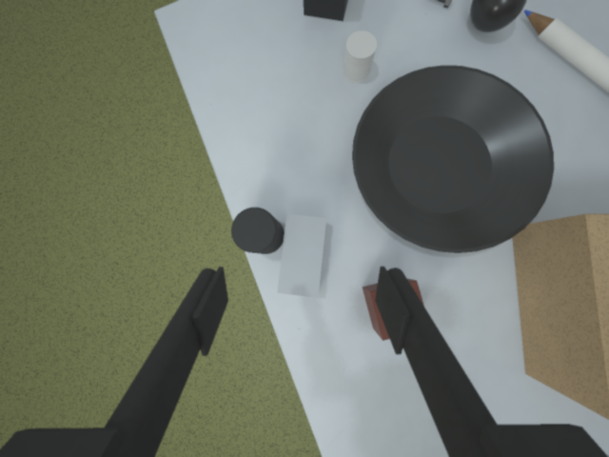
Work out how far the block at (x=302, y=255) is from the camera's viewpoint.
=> 0.196 metres.
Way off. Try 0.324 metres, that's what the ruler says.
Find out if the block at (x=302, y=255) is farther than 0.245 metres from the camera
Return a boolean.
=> True
